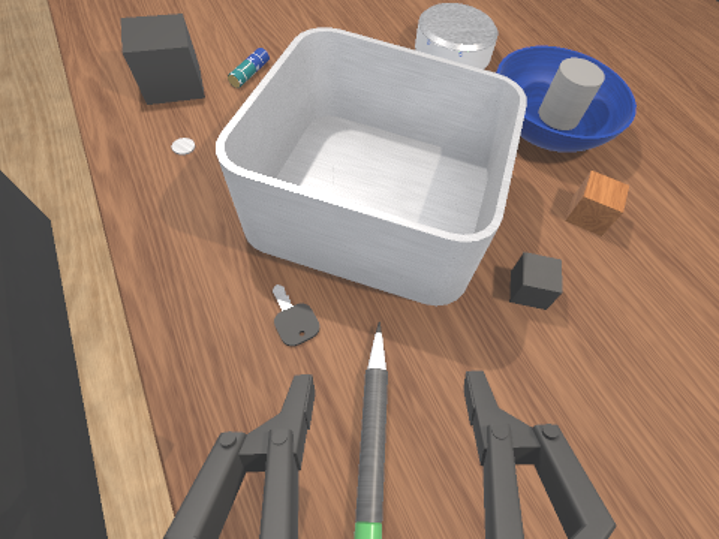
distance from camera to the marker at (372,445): 24.2 cm
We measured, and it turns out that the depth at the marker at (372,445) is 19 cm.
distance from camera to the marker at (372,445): 19 cm
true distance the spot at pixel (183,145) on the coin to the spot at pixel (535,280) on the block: 24.2 cm
